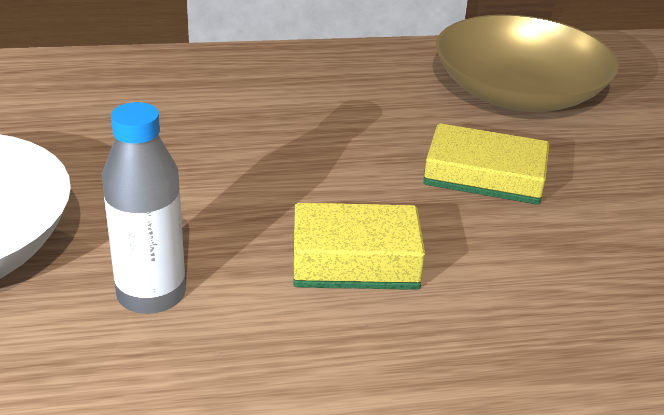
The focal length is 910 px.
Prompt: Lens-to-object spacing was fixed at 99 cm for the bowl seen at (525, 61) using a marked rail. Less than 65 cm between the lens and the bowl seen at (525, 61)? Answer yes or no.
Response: no

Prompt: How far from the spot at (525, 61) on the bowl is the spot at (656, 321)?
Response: I get 40 cm.

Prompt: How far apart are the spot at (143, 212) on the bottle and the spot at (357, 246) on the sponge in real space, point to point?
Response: I get 16 cm.

